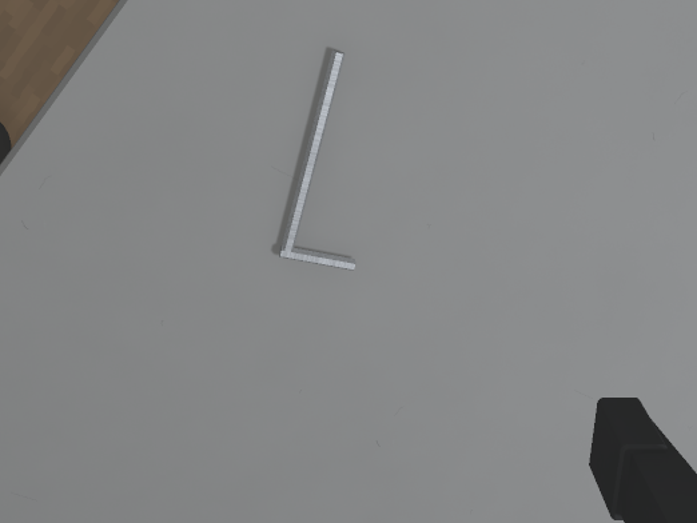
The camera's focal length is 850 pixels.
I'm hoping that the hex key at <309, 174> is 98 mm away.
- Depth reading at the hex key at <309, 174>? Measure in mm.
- 324 mm.
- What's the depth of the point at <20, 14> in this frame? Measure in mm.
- 1022 mm.
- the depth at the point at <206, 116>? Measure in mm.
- 313 mm.
